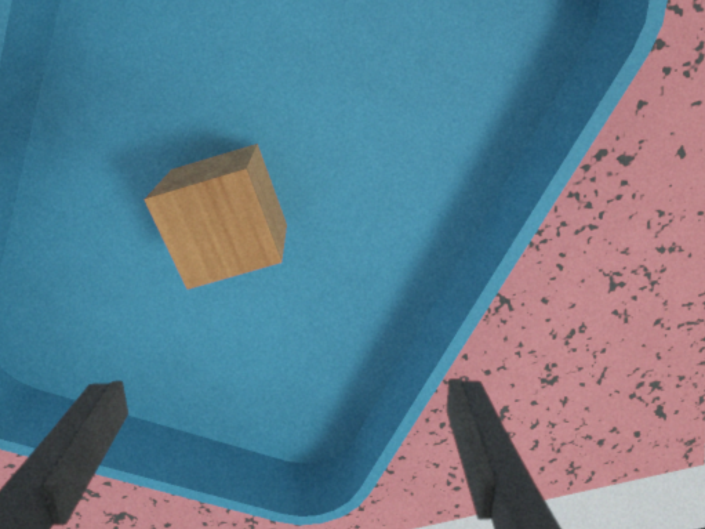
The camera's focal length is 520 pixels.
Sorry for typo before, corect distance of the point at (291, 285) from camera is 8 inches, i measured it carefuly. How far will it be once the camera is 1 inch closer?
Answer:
7 inches
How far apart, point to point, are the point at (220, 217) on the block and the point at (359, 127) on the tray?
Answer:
2.3 inches
